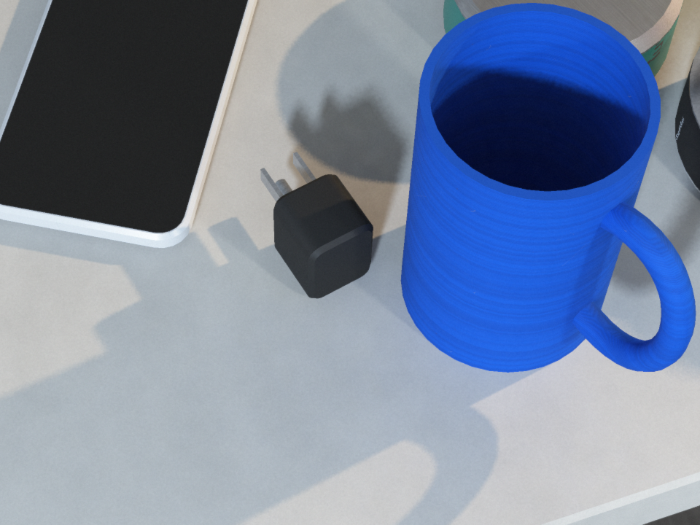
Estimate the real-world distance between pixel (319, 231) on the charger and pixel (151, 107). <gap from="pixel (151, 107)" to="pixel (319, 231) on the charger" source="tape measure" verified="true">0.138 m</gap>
It comes to 0.138 m.
